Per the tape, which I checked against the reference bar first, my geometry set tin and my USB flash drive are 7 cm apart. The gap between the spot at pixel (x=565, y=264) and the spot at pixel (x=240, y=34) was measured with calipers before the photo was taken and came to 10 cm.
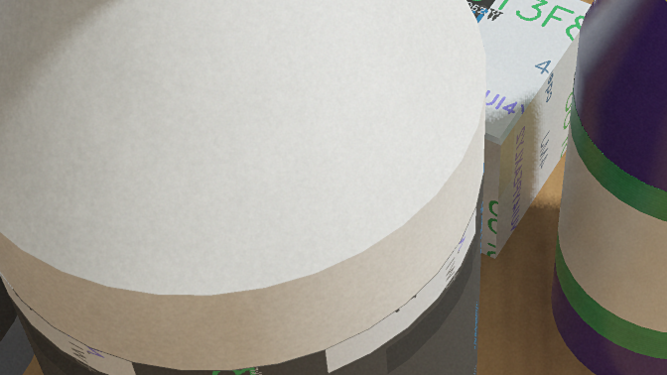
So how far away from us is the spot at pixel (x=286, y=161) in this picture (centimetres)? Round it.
12
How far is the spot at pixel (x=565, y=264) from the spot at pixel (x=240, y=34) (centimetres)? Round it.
10
